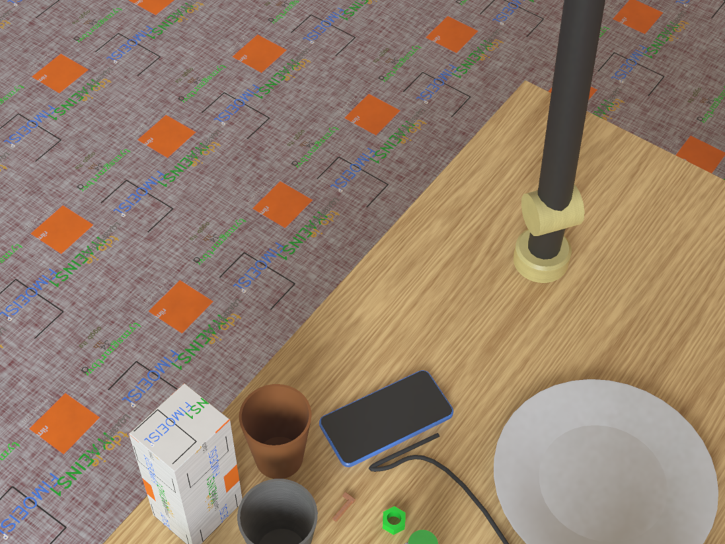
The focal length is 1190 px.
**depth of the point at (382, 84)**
Its depth is about 2.76 m.

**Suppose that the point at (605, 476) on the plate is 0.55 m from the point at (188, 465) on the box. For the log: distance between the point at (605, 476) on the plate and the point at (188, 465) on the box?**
You said it's 0.55 m.

